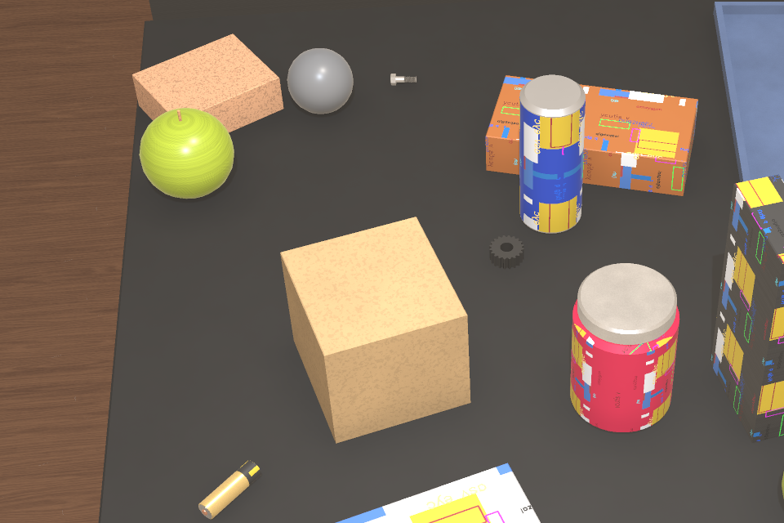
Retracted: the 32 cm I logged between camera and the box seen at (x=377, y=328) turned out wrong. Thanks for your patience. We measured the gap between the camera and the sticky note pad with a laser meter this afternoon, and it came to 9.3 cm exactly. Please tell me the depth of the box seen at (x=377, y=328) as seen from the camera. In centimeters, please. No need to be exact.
112 cm.
